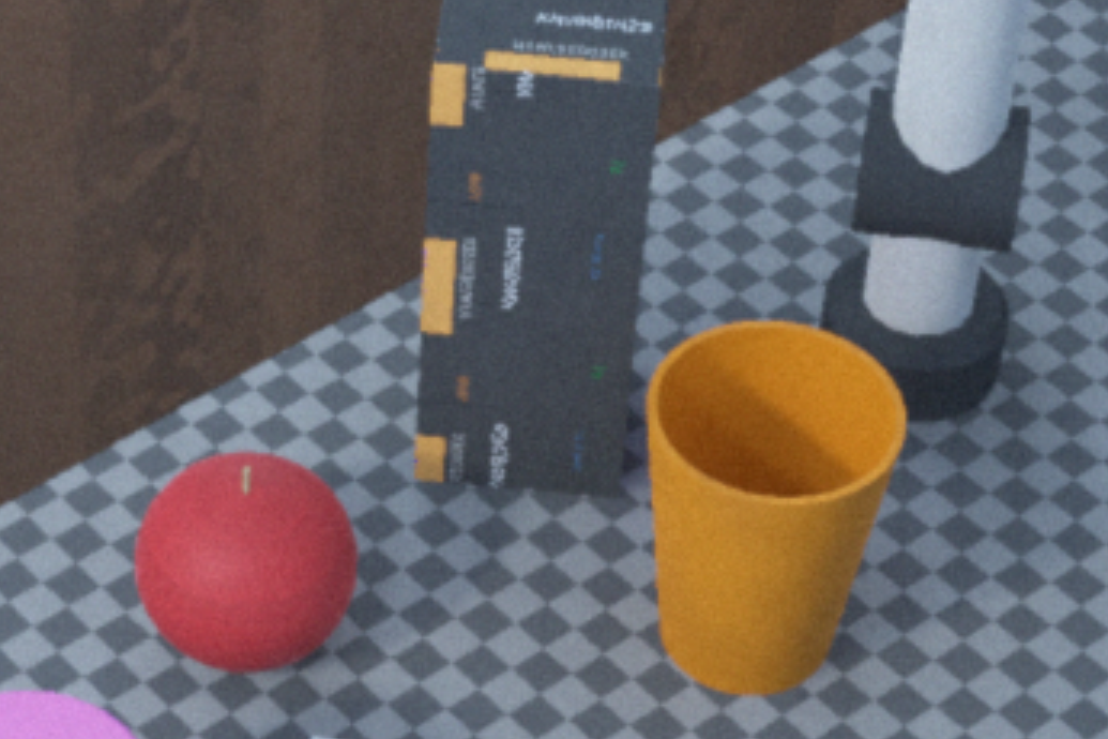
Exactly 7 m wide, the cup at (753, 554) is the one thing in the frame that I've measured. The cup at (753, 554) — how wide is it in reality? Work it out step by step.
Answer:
7 m can't be right, so I'll go by the picture.
Depth ≈ 124.4 cm
Endpoints: (653, 509), (878, 509)
Apparent size = 878 − 653 = 225 px
Focal length ≈ 3780 px
True size = depth × apparent size / focal length = 124.4 × 225 / 3780 = 7.4 cm
